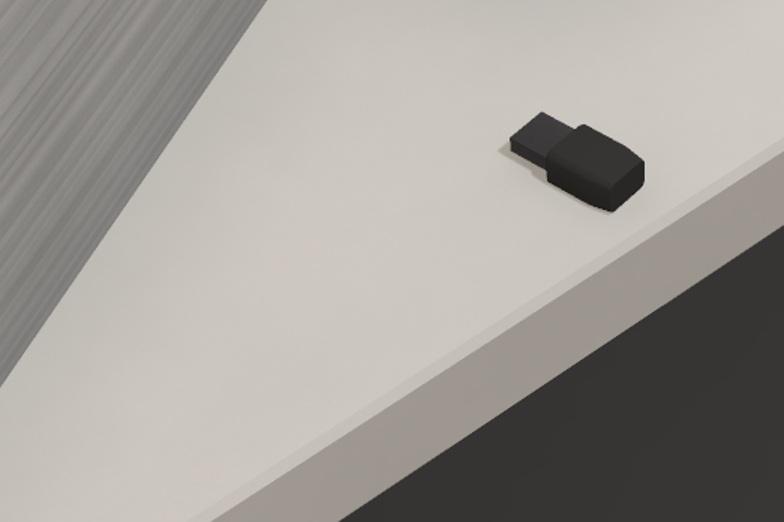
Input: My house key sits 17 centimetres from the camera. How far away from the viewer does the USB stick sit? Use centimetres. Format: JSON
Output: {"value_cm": 55.8}
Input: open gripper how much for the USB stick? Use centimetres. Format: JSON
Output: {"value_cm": 1.6}
